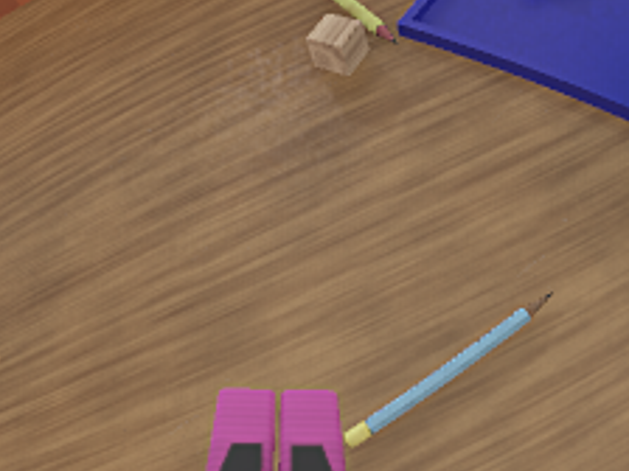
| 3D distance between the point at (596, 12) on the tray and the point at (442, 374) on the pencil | 27 cm |
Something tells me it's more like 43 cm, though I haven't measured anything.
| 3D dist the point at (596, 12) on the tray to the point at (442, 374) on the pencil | 27 cm |
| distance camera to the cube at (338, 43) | 37 cm |
